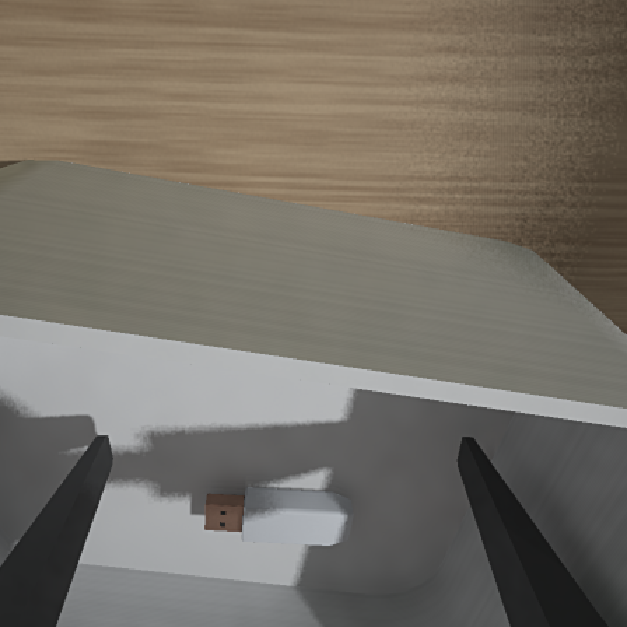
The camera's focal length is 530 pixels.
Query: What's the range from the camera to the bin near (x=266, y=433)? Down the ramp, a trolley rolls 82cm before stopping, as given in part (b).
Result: Relative to the camera, the bin near (x=266, y=433) sits at a depth of 16.1cm.
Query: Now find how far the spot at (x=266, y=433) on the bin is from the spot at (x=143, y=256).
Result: Taking depth into account, the spot at (x=266, y=433) on the bin and the spot at (x=143, y=256) are 8.8cm apart.
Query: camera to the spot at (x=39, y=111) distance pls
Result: Seen from the camera, the spot at (x=39, y=111) lies at a depth of 11.6cm.
